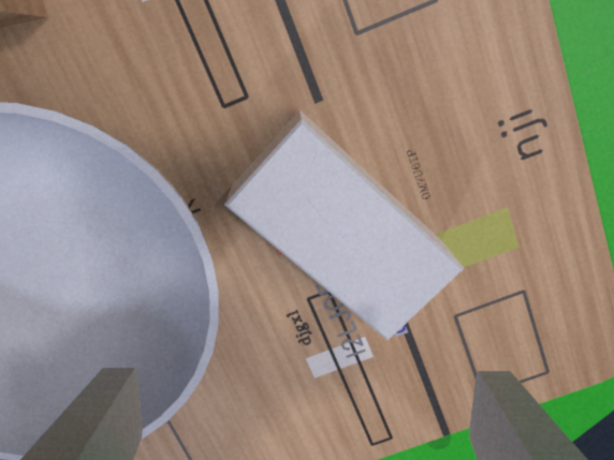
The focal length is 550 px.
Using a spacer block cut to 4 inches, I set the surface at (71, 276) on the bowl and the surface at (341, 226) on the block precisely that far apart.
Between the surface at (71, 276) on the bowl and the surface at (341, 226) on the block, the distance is 4 inches.
